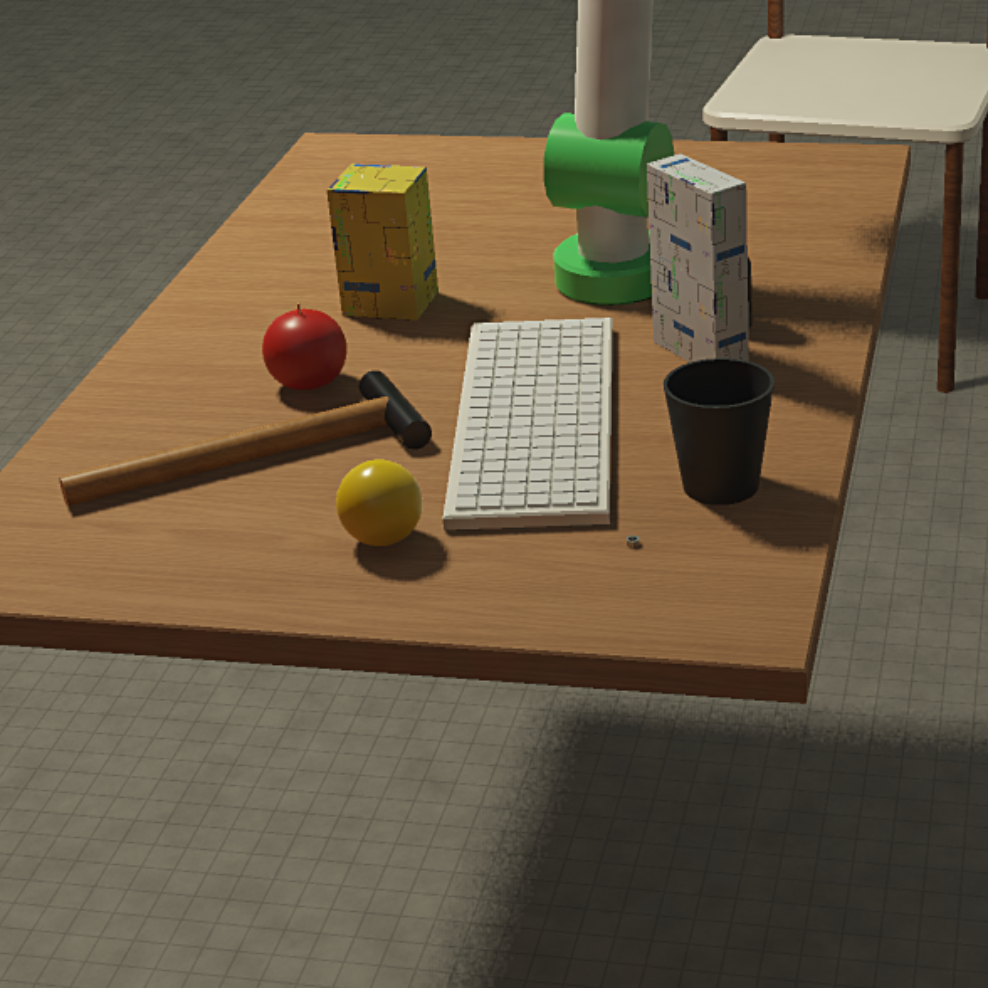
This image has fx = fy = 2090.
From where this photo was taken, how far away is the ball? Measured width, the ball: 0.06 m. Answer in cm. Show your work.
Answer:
True span = 6.0 cm (your figure)
Endpoints: (336, 503), (422, 503)
Apparent span = 422 − 336 = 86 px
Depth = focal length × true span ÷ apparent span = 2090 × 6.0 ÷ 86 = 145.8 cm
